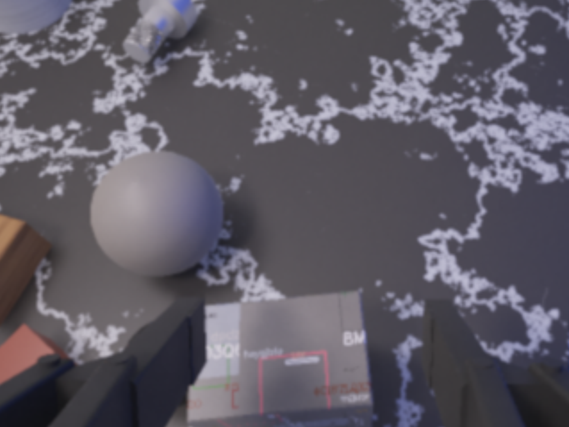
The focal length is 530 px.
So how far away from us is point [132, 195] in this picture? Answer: 26.2 centimeters
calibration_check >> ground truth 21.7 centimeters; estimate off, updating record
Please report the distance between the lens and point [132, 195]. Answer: 21.7 centimeters
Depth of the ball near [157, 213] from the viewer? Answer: 21.6 centimeters
